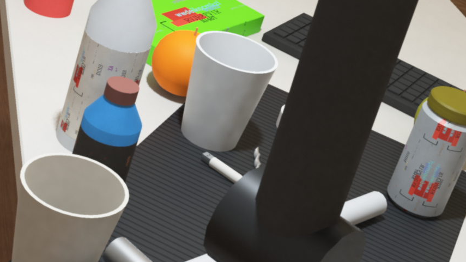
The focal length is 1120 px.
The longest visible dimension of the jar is 14.1 cm.
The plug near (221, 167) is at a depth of 115.2 cm.
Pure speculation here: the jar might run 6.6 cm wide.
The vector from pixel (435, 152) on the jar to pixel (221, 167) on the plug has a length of 22.2 cm.
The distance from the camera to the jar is 115.7 cm.
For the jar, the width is 6.3 cm.
